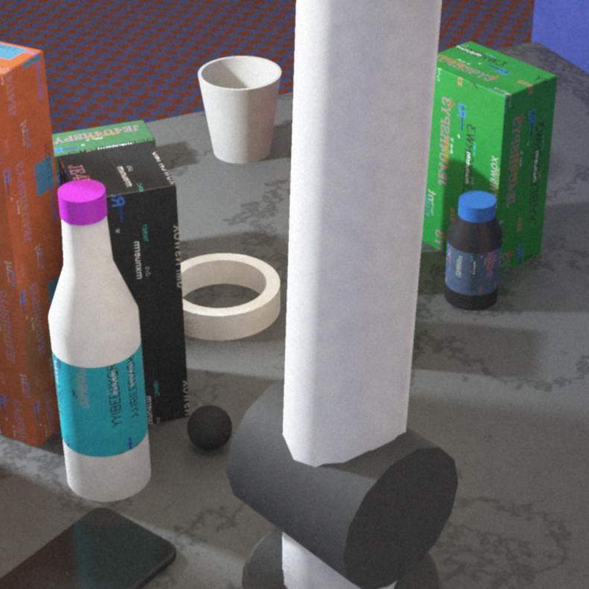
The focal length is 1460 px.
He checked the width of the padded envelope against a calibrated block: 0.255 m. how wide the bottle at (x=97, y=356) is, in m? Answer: 0.059 m
